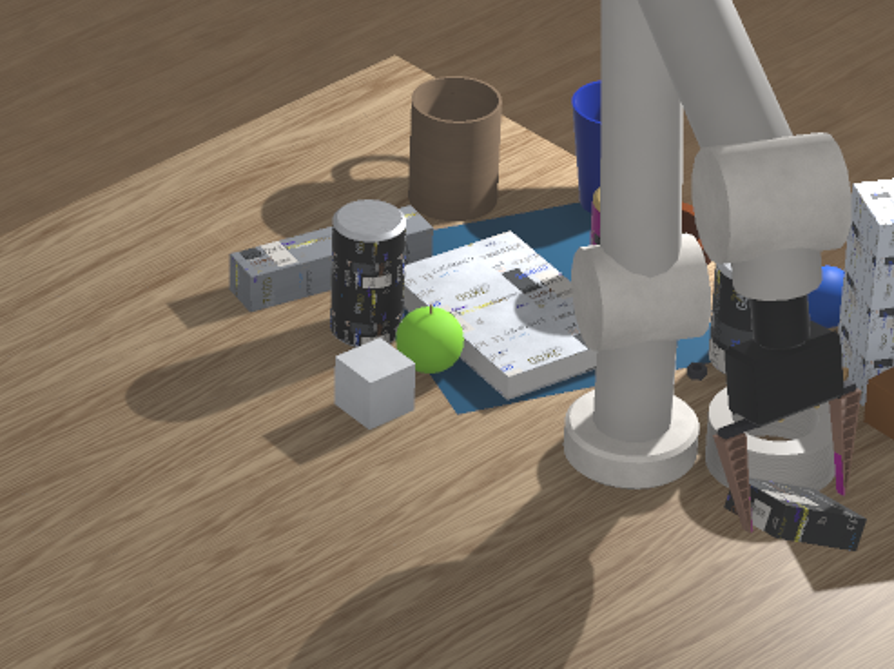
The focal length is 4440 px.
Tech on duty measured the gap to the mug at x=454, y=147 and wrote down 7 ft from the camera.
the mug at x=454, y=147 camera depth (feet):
7
